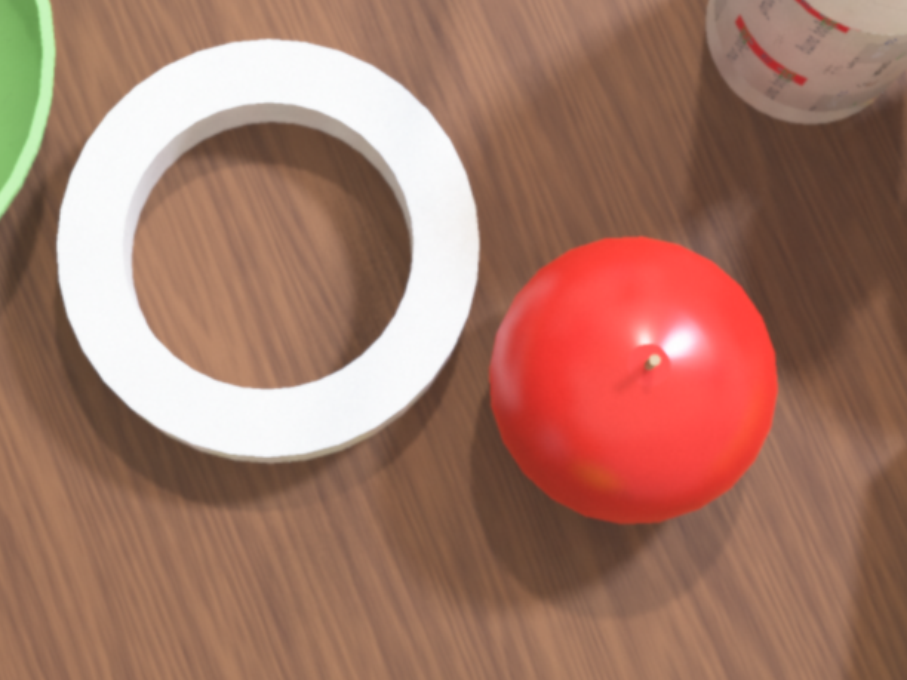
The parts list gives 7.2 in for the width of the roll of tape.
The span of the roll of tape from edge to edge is 7.2 in.
